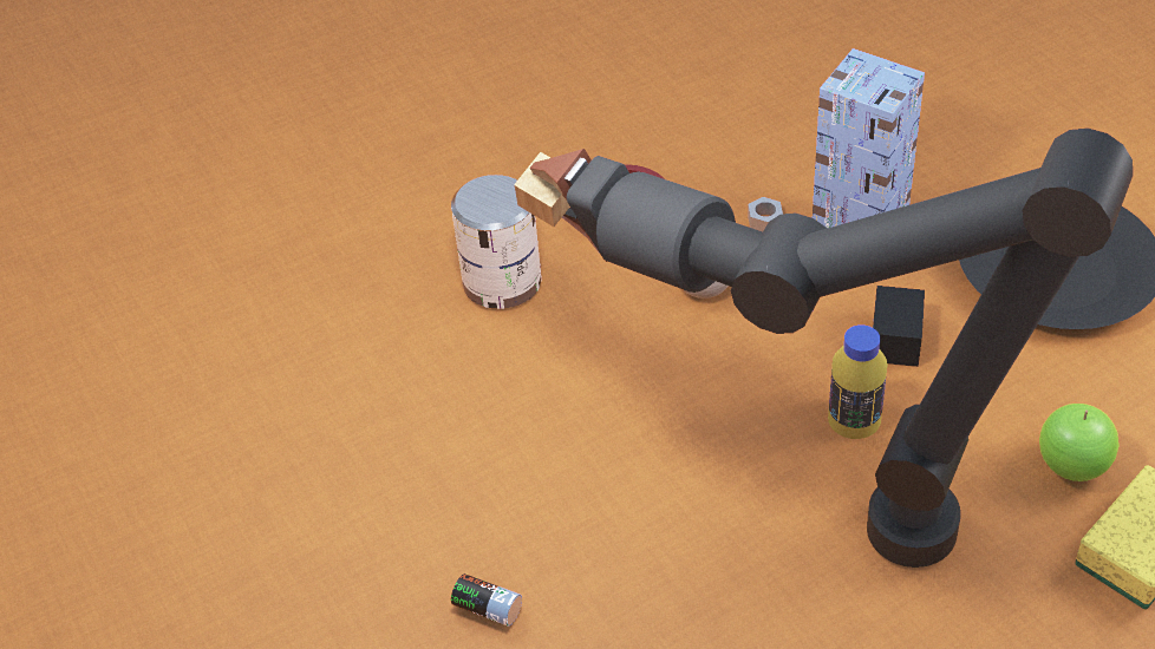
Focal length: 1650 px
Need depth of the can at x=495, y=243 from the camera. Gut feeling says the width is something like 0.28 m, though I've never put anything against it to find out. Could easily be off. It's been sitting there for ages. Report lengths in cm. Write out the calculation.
True size ~ 7.2 cm
Endpoints: (457, 248), (536, 236)
Apparent size = sqrt((536 - 457)**2 + (248 - 236)**2) = 80 px
Depth = focal length * true size / apparent size = 1650 * 7.2 / 80 = 148.5 cm
